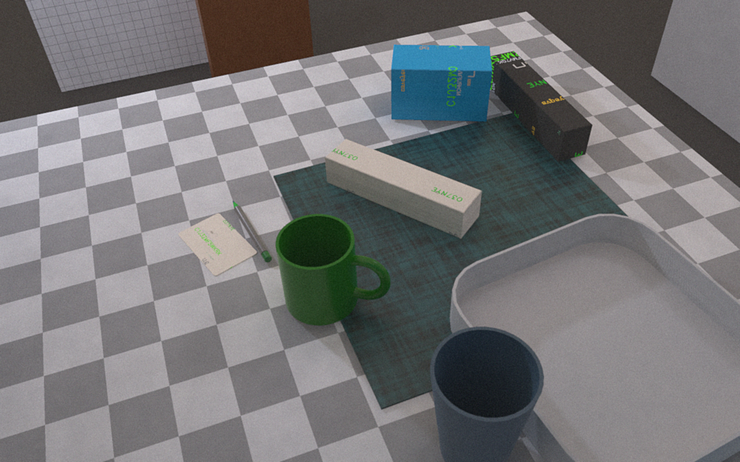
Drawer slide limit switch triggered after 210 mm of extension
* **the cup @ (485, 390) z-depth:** 558 mm
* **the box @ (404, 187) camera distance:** 747 mm
